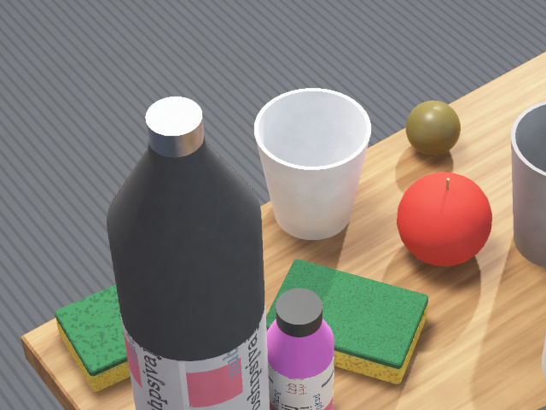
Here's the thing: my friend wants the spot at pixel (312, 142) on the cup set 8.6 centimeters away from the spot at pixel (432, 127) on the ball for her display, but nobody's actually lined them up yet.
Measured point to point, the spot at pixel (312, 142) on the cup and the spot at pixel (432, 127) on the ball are 9.8 centimeters apart.
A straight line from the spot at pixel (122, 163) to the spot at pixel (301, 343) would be 130.7 centimeters long.
